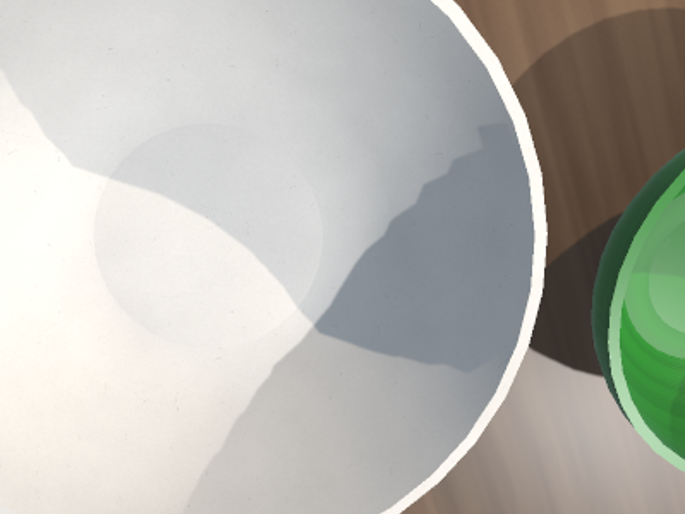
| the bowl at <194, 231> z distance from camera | 8 inches |
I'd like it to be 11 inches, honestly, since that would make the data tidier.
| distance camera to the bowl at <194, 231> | 8 inches |
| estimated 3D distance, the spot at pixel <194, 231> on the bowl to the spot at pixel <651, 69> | 6 inches |
